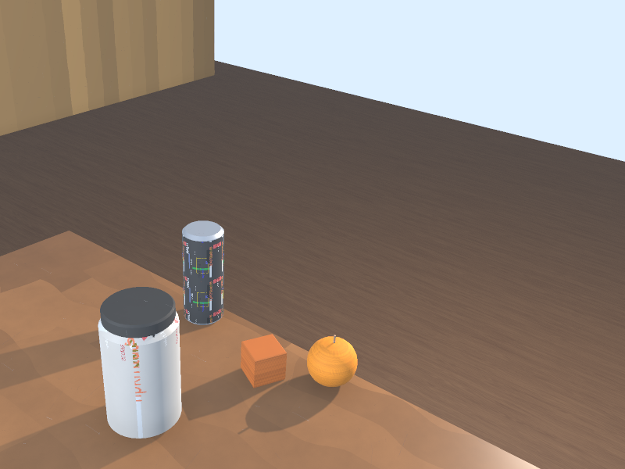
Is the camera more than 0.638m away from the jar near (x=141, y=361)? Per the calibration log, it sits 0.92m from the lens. Yep.
